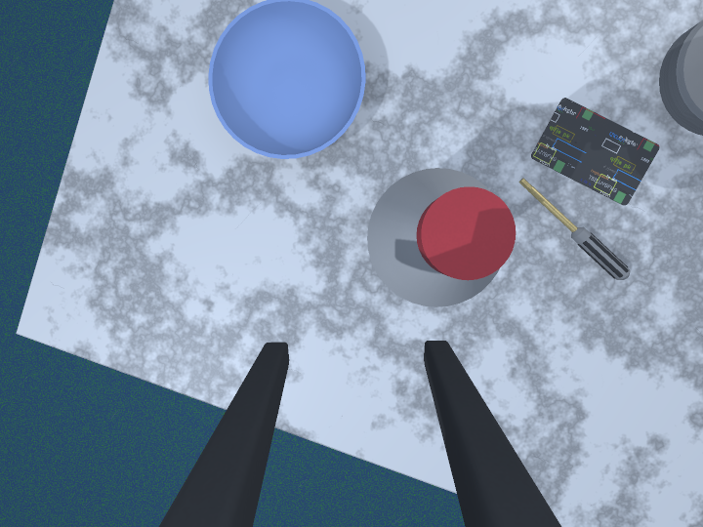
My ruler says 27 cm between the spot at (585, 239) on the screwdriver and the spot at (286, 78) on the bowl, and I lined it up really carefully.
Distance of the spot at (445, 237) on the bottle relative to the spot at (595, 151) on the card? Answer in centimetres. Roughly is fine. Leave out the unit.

26

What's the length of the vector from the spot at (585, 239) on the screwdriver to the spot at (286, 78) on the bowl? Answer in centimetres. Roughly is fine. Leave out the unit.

27

